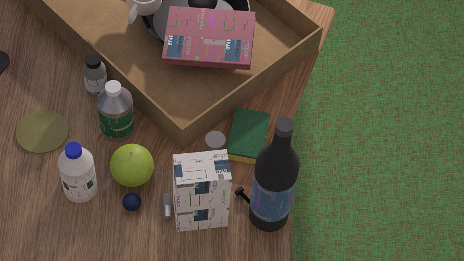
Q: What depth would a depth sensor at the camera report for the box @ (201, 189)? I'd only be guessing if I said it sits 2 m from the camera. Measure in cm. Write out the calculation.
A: Actual span ~ 10.1 cm
Edge pixels: (173, 193), (231, 187)
Span in pixels = sqrt((231 - 173)**2 + (193 - 187)**2) = 58 px
Focal length ~ 820 px
Depth = focal length * actual span / span in pixels = 820 * 10.1 / 58 = 142.8 cm
